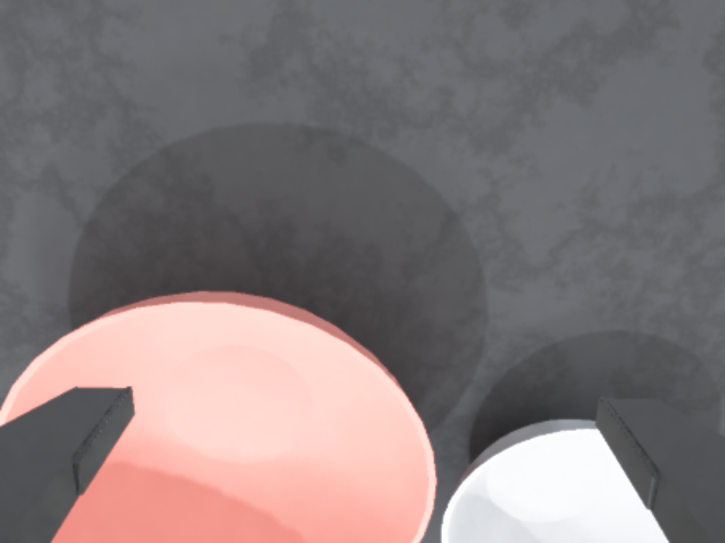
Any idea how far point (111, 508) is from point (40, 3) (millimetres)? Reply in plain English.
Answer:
Between point (111, 508) and point (40, 3), the distance is 242 mm.
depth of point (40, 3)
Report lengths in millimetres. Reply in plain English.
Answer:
Measured from the camera, point (40, 3) is 227 mm away.
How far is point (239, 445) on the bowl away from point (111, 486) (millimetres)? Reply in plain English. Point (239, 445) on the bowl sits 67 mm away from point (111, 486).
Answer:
Between point (239, 445) on the bowl and point (111, 486), the distance is 67 mm.
